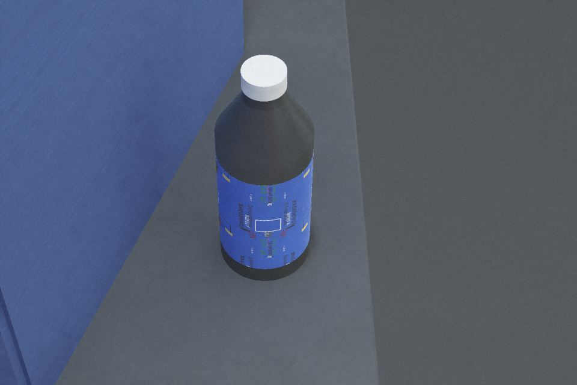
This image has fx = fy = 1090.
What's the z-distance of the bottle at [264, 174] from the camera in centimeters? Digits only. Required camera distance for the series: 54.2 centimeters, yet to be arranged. 72.7
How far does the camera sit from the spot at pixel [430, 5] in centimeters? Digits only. 227.1
